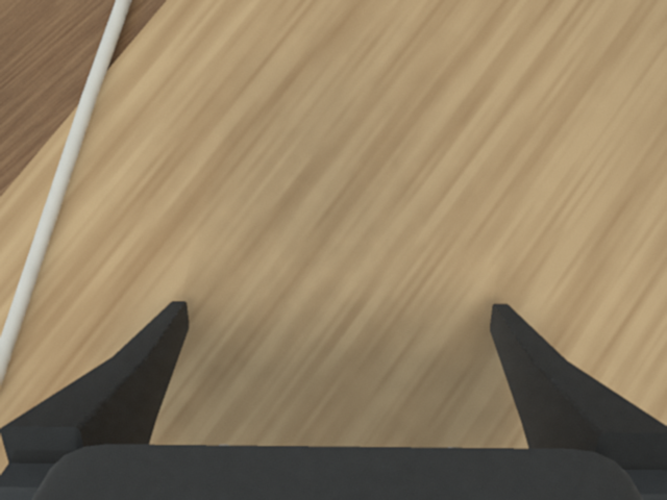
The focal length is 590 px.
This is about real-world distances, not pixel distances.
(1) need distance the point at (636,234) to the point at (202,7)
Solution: 14 cm
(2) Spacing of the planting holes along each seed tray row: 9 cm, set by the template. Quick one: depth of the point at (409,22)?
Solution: 18 cm
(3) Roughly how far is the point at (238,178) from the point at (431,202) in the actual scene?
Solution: 6 cm
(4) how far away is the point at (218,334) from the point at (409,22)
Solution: 11 cm
